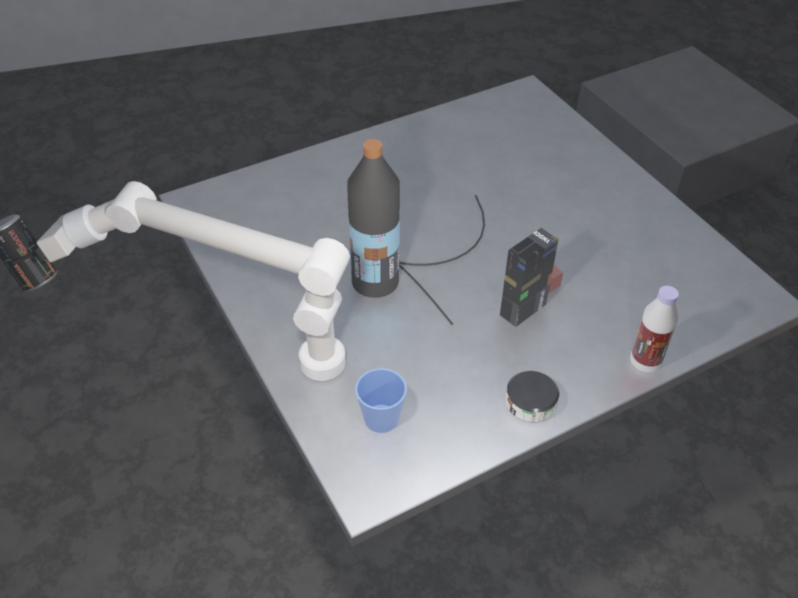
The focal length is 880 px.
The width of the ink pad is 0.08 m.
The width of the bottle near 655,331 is 0.05 m.
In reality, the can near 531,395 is 0.08 m wide.
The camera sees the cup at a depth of 1.42 m.
